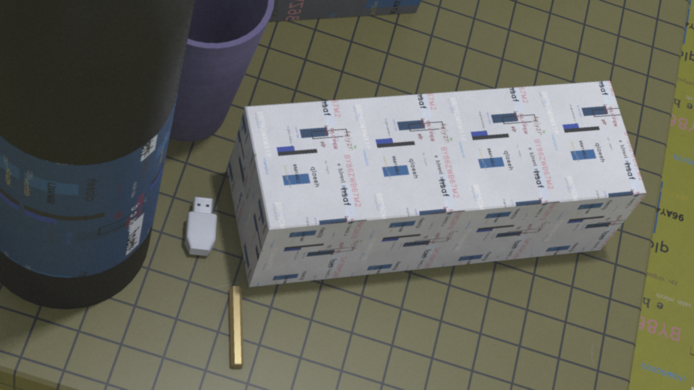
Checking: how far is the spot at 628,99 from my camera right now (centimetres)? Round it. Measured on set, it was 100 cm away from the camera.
100 cm
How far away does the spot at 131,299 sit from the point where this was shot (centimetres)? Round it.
86 cm
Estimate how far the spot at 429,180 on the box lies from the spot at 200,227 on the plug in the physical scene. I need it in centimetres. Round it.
14 cm
